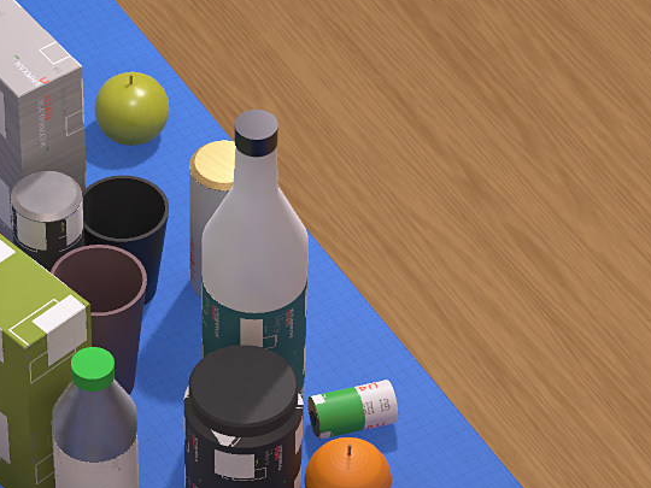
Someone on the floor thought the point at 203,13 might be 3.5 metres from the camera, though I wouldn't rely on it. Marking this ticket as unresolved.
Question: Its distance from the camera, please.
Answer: 4.28 metres

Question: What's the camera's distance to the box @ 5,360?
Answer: 2.52 metres

